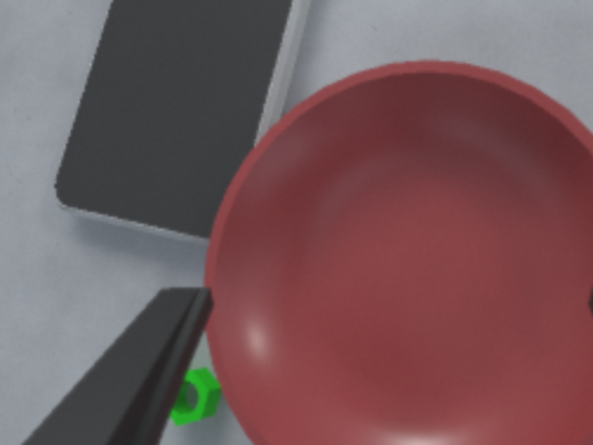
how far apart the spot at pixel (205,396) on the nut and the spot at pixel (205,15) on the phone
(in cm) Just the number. 11
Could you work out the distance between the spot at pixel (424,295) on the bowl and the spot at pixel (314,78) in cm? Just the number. 7
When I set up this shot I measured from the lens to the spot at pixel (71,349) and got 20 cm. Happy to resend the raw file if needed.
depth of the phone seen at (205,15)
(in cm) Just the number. 19
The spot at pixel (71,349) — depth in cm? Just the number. 20
